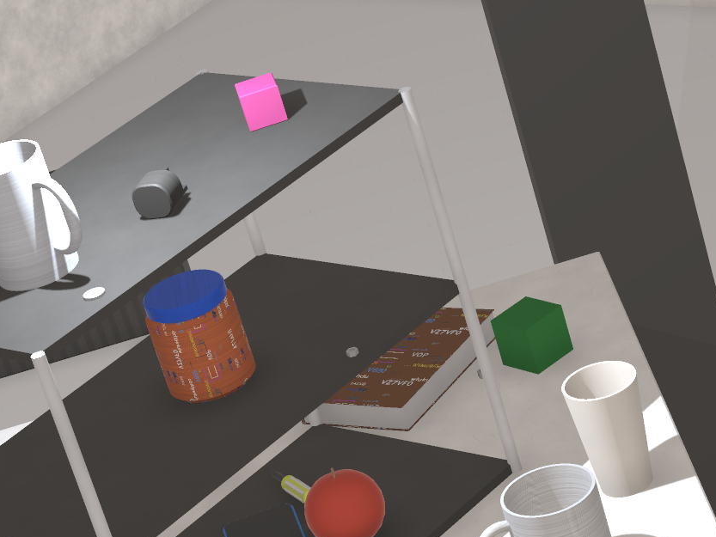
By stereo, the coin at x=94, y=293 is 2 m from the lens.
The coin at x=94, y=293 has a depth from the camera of 2 m.
